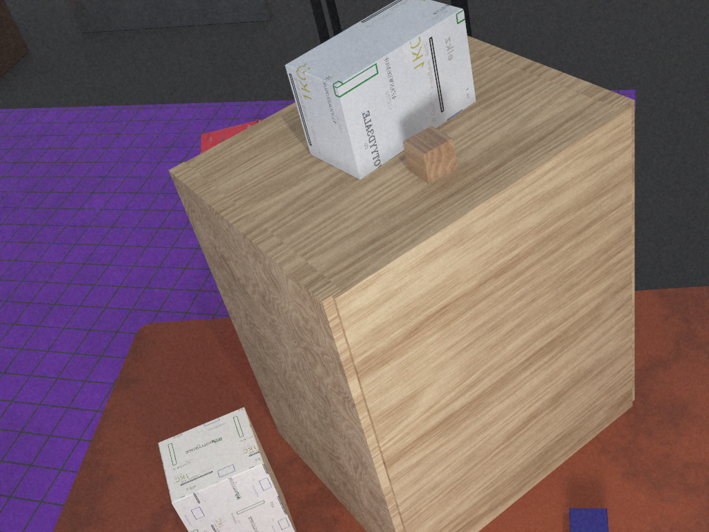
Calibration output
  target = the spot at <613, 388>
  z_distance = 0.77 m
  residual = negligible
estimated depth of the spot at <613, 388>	0.77 m.
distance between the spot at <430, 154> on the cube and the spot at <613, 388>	0.324 m.
